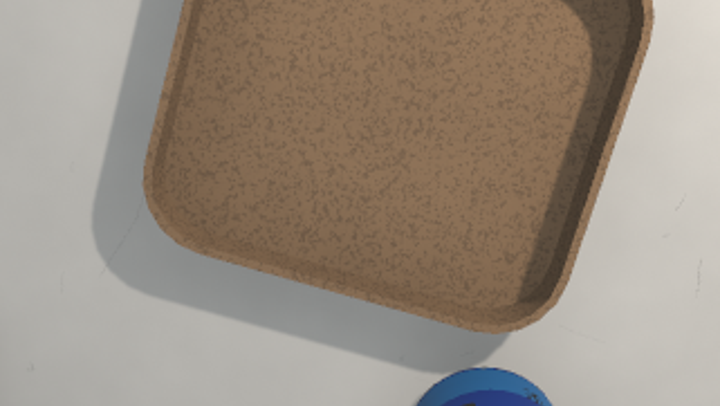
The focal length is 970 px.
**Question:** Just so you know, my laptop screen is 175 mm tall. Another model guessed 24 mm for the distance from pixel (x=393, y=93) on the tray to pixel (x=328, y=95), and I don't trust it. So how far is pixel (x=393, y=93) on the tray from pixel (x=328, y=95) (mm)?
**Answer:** 29

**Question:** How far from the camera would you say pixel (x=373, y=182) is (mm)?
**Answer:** 449

